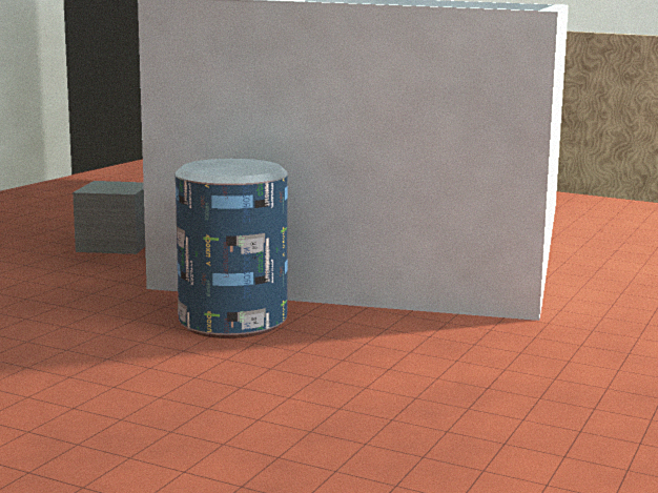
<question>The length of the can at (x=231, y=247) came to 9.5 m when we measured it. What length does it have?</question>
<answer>I think there's been a mix-up: it looks like 0.12 m, not 9.5 m.</answer>
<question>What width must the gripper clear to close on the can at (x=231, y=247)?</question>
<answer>Around 0.071 m, I'd say.</answer>
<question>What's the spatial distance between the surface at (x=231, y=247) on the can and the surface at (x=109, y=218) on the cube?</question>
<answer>approx 0.249 m</answer>
